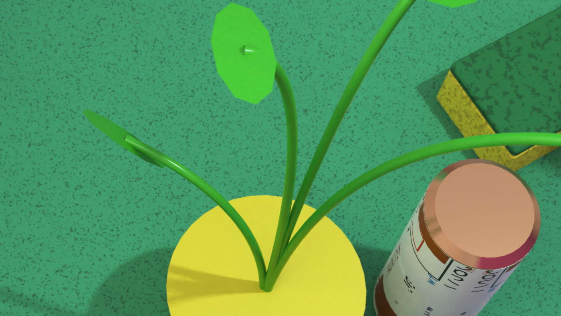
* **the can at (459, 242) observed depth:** 56.9 centimeters
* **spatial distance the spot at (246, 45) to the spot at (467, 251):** 20.5 centimeters
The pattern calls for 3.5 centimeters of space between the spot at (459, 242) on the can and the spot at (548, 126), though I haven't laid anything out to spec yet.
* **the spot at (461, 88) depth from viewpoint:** 71.8 centimeters
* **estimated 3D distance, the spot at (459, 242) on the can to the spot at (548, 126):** 16.1 centimeters
